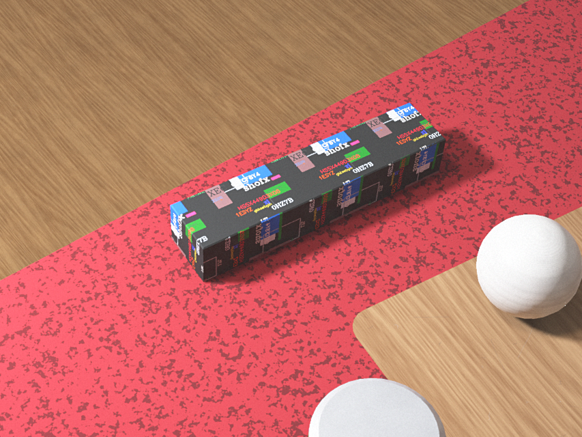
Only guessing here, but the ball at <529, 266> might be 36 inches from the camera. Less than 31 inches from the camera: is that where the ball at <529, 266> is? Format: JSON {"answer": true}
